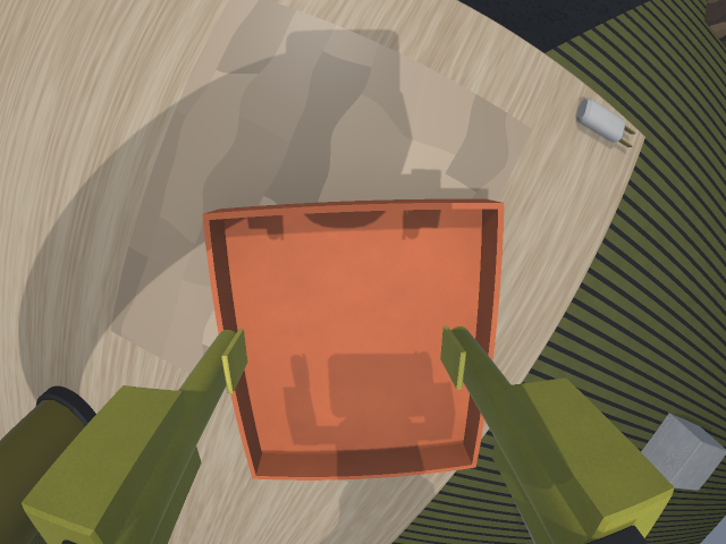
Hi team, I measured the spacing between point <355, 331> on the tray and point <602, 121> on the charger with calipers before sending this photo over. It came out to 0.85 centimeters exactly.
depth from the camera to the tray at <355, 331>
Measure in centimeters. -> Approx. 28.3 centimeters
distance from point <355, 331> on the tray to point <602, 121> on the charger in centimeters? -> I think there's been a mix-up: it looks like 25.7 centimeters, not 0.85 centimeters.
